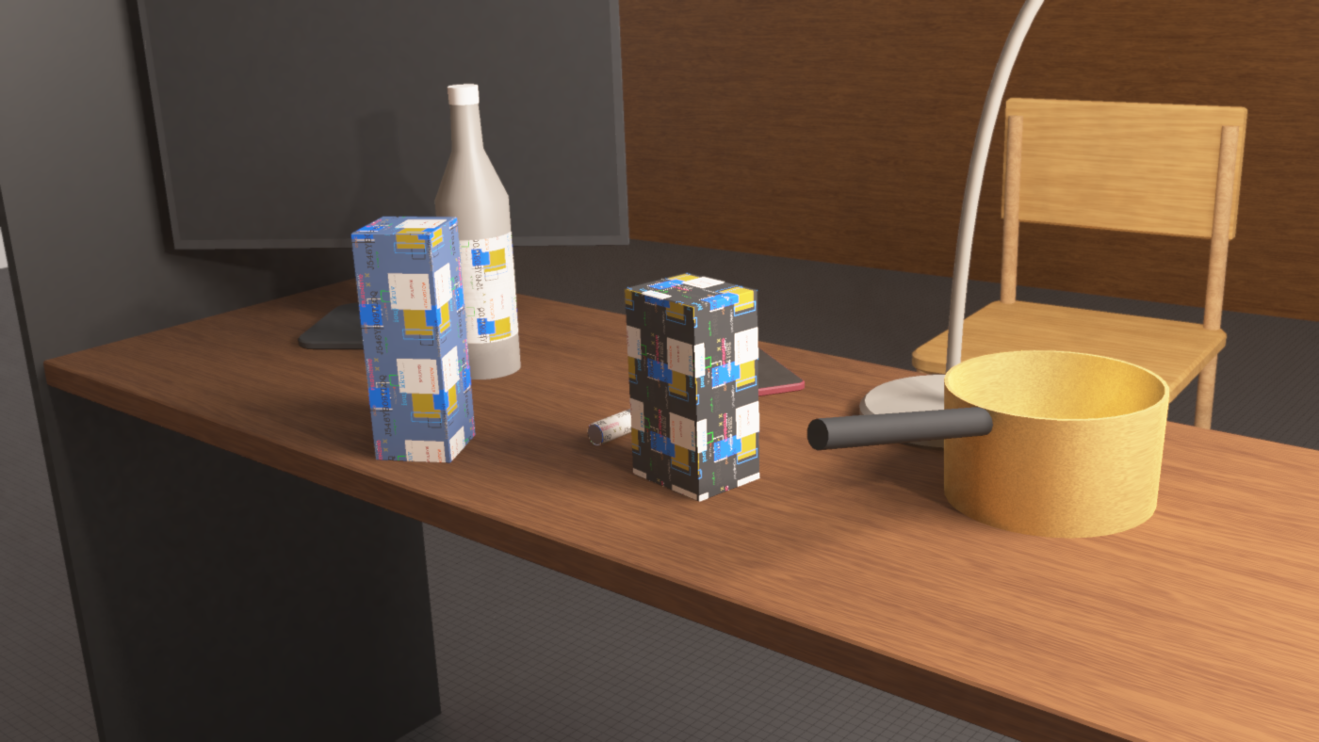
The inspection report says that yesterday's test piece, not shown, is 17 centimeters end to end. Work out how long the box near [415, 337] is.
21.8 centimeters
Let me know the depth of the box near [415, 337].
117.1 centimeters
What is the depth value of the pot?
99.8 centimeters
